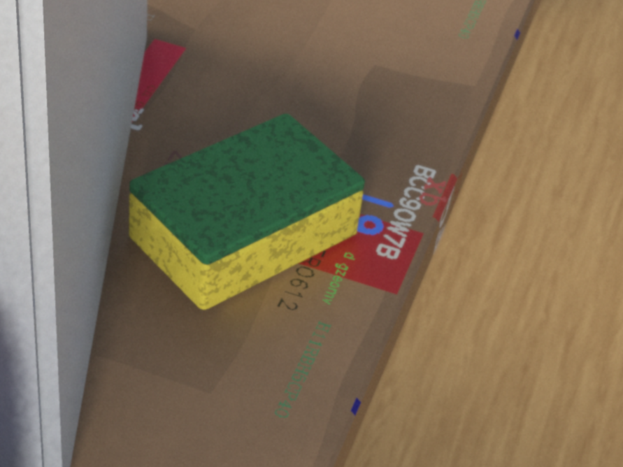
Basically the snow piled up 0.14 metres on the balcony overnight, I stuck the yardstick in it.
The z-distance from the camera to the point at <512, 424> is 1.786 metres.
